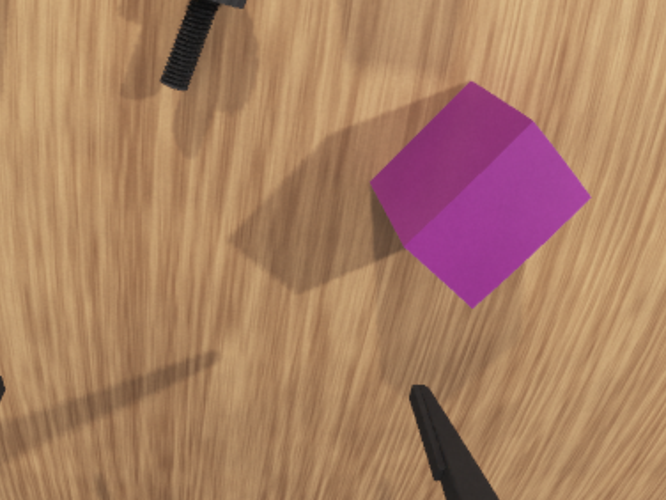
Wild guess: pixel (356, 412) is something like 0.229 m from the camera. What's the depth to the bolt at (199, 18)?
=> 0.132 m
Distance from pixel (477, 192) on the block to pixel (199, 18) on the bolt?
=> 0.079 m
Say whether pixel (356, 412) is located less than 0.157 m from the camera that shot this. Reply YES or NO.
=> NO
